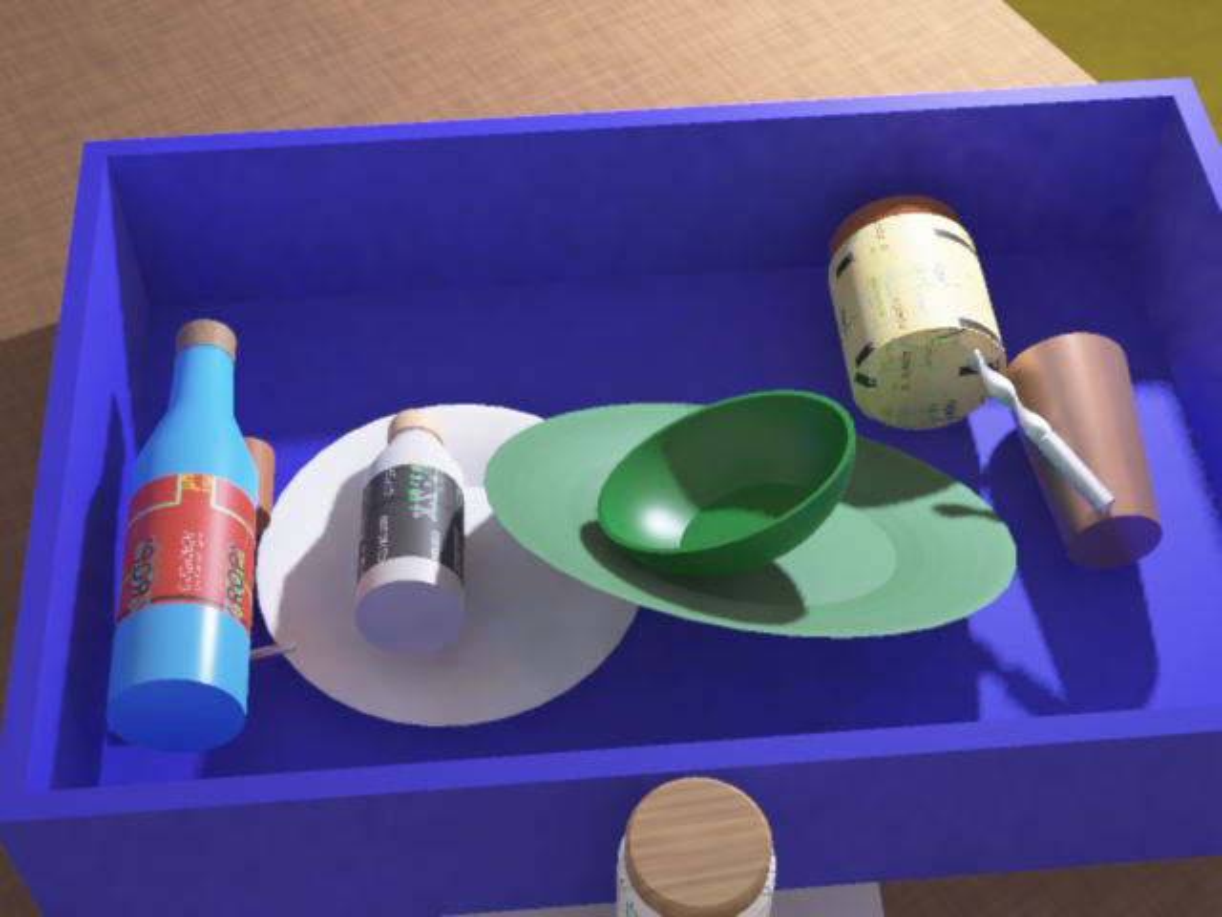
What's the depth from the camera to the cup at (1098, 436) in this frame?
About 0.924m.

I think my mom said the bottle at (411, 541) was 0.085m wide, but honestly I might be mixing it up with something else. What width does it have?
It measures about 0.049m.

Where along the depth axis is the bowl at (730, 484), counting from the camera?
Roughly 0.895m.

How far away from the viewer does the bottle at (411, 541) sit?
0.87m or so.

